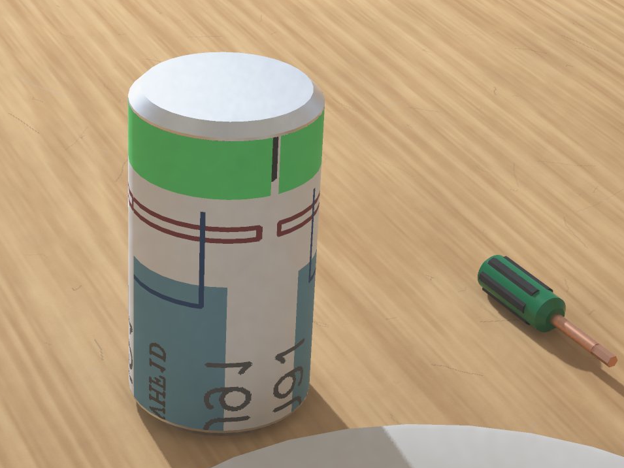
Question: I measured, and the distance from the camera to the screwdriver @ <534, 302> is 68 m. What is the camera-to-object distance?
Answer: That 68 m doesn't fit this picture. I'd estimate 68.5 centimetres.

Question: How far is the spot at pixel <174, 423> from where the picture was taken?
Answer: 61.6 centimetres

